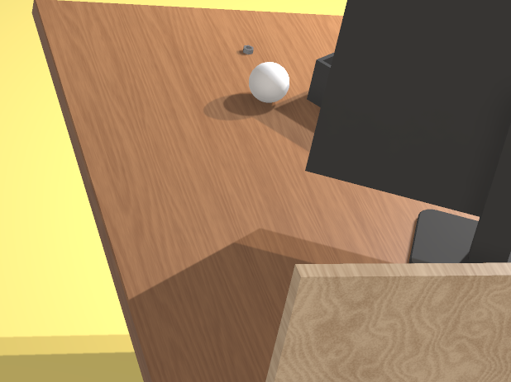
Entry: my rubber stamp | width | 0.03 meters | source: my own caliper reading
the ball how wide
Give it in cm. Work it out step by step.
Distance from the camera ≈ 272.4 cm
Opposite edges: (249, 82), (288, 82)
Span in pixels = 288 − 249 = 39 px
Focal length ≈ 1720 px
Actual span = distance from the camera × span in pixels / focal length = 272.4 × 39 / 1720 = 6.2 cm
